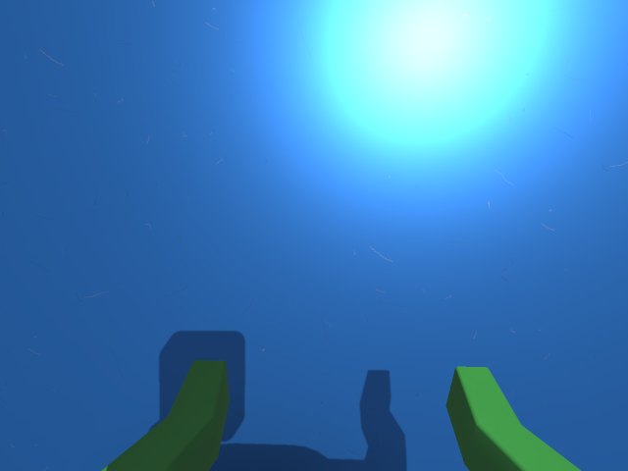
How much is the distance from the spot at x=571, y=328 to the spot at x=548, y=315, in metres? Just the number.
0.012

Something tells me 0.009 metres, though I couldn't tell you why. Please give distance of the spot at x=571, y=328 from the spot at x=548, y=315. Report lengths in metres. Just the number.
0.012

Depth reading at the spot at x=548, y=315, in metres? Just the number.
0.201

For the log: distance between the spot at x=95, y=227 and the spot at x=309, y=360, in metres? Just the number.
0.115

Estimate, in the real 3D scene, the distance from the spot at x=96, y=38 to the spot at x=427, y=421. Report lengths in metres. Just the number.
0.227

